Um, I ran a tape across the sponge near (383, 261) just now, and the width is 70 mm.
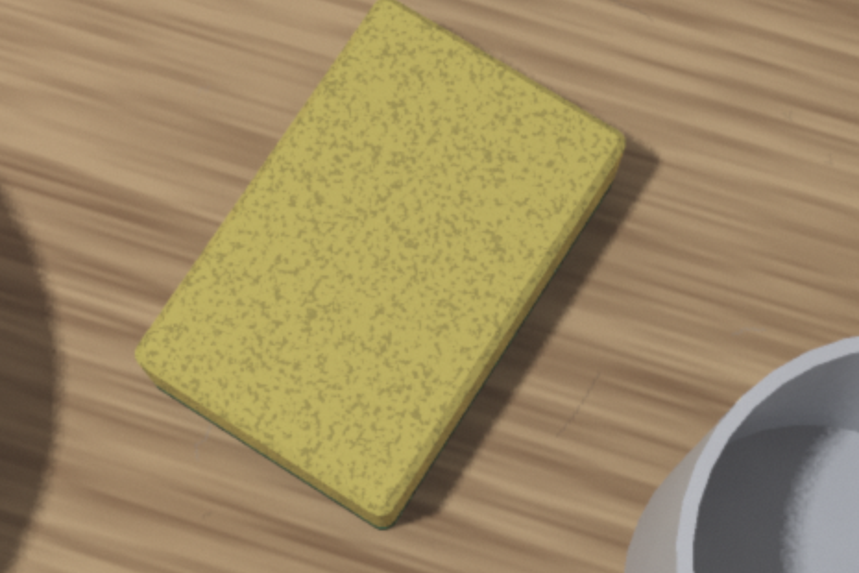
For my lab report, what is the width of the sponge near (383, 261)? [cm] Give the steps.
Actual size ≈ 7.0 cm (given)
There's nothing to calculate: the width is 7.0 cm.
